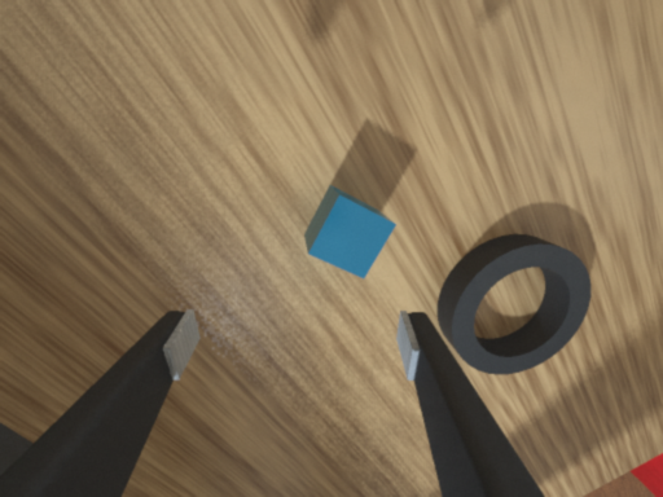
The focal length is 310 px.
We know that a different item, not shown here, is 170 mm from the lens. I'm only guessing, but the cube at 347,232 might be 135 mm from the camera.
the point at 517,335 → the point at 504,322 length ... 15 mm
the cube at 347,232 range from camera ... 176 mm
